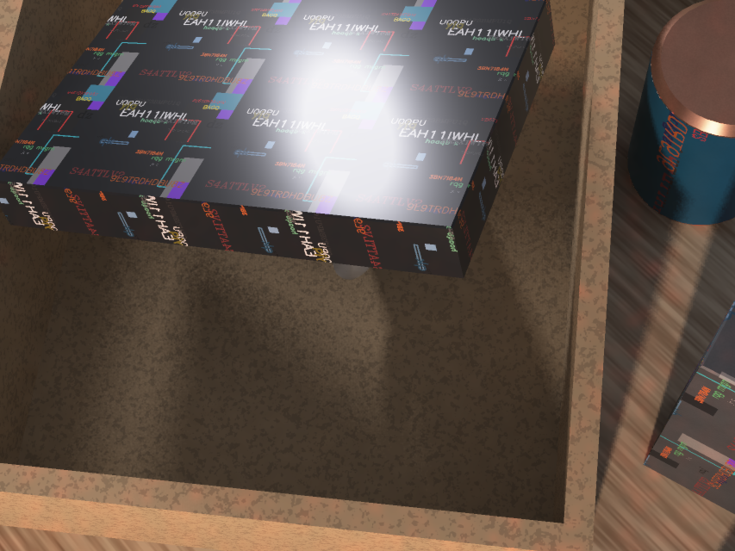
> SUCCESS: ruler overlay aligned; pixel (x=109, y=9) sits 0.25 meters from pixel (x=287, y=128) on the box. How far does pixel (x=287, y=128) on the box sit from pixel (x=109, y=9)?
0.25 meters
